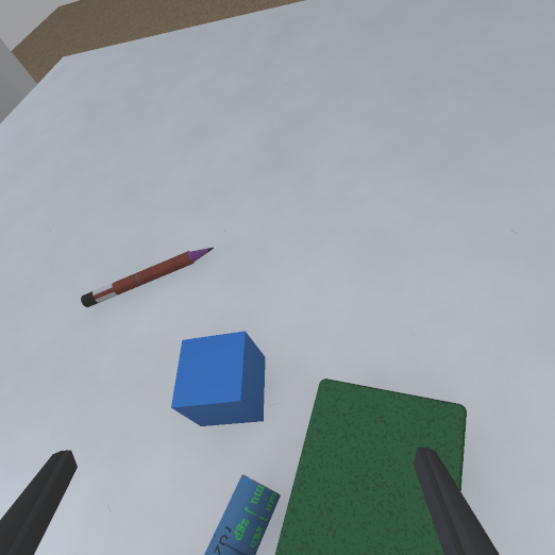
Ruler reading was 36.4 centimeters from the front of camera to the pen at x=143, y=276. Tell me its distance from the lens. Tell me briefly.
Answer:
The pen at x=143, y=276 sits 36.4 centimeters from the camera.
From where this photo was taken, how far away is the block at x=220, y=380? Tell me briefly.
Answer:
The block at x=220, y=380 is at a depth of 24.5 centimeters.
